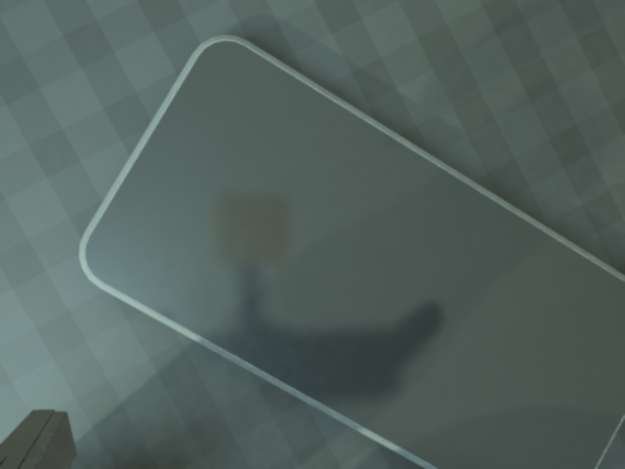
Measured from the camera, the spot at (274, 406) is 0.148 m away.
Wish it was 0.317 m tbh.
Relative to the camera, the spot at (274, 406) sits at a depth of 0.148 m.
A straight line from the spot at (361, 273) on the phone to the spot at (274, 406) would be 0.044 m long.
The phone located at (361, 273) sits 0.142 m from the camera.
